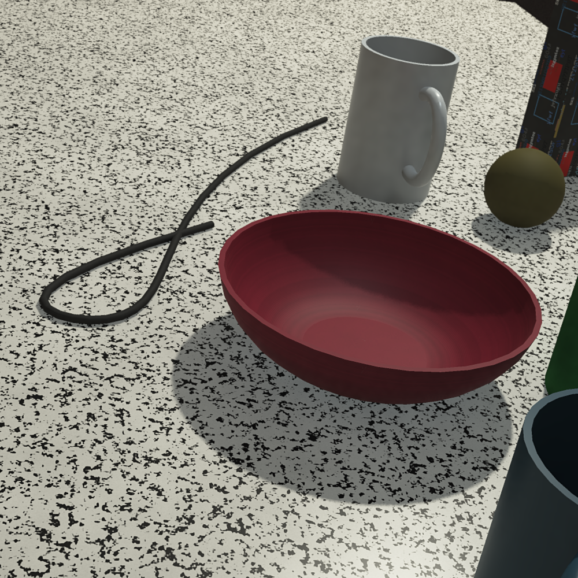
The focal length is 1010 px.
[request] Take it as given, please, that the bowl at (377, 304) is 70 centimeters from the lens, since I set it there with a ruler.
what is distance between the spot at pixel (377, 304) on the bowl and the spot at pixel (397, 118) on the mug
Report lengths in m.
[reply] I get 0.213 m.
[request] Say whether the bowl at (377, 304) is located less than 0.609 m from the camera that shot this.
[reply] No
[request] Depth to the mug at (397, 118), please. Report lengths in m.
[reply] 0.845 m.
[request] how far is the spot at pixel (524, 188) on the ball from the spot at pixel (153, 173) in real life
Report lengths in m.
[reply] It comes to 0.312 m.
